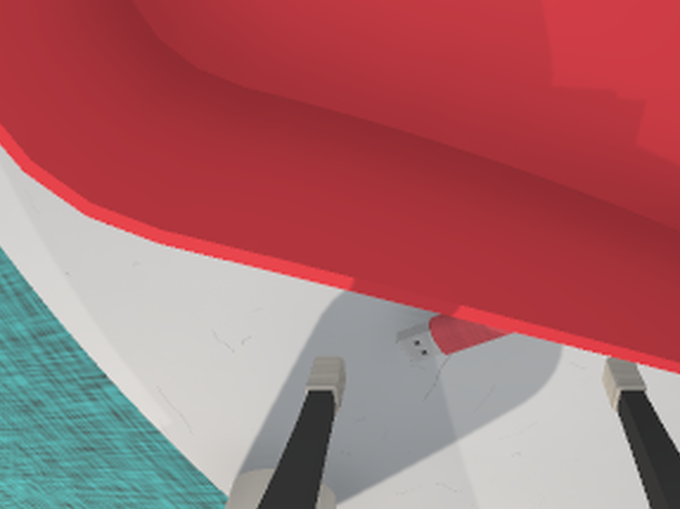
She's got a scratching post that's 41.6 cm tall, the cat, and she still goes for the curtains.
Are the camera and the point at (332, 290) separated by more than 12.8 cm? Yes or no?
yes

